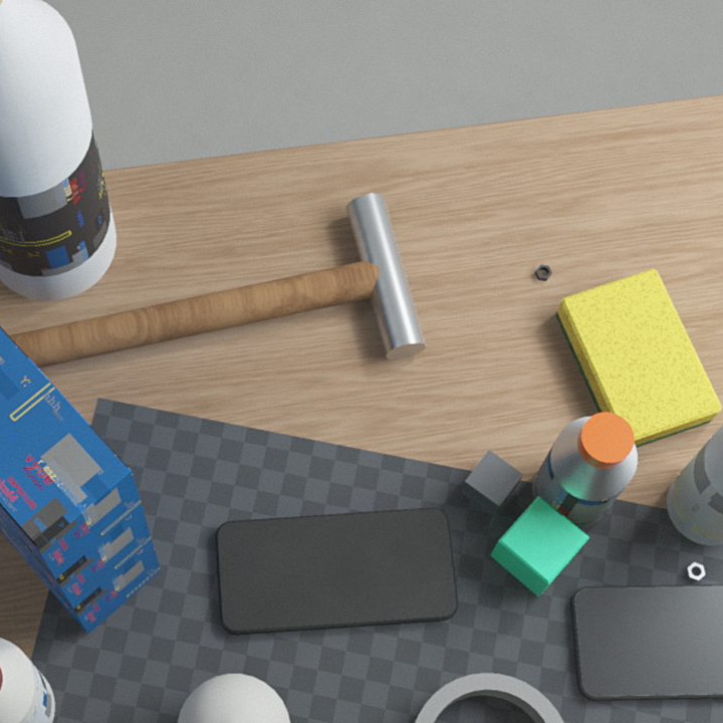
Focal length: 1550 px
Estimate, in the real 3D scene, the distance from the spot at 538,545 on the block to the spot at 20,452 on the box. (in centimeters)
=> The direct distance between the spot at 538,545 on the block and the spot at 20,452 on the box works out to 34 cm.
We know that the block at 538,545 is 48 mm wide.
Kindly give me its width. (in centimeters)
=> The width of the block at 538,545 is 4.8 cm.
